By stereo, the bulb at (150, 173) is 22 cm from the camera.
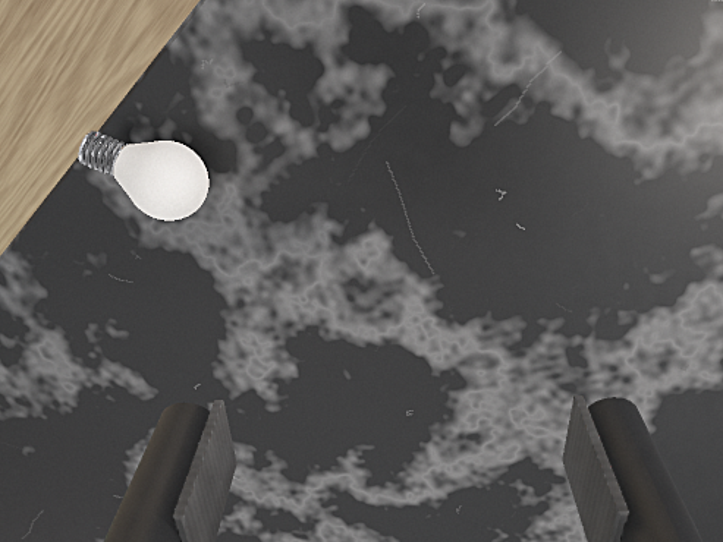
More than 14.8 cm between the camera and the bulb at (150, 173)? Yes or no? yes
